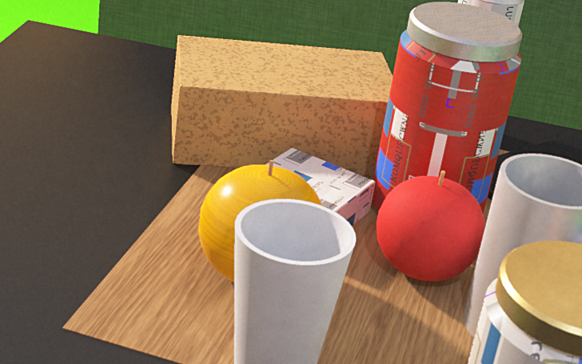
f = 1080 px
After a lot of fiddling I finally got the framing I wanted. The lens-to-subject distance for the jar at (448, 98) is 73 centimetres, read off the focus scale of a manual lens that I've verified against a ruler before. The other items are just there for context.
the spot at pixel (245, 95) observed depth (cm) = 81
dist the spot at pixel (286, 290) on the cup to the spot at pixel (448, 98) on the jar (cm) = 22
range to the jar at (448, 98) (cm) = 73
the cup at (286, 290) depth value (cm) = 57
